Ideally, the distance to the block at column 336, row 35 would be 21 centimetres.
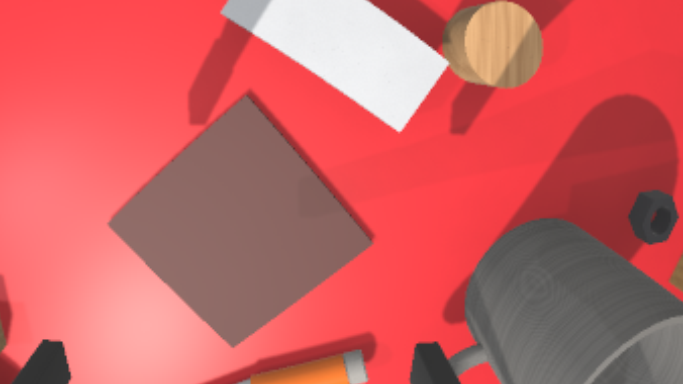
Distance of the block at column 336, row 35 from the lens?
17.4 centimetres.
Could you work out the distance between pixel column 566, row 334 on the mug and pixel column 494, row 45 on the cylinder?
11.1 centimetres.
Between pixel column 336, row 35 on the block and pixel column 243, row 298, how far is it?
12.6 centimetres.
